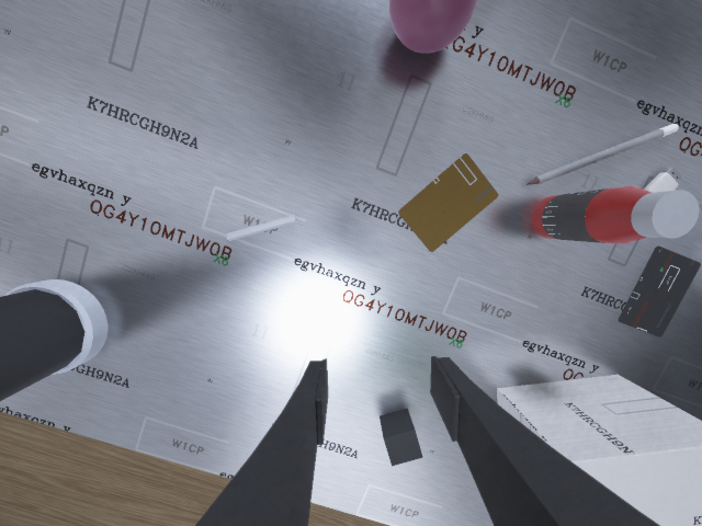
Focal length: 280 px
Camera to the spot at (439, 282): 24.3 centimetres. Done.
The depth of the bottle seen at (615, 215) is 16.7 centimetres.
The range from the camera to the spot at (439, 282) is 24.3 centimetres.
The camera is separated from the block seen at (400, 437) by 23.3 centimetres.
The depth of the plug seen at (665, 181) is 22.8 centimetres.
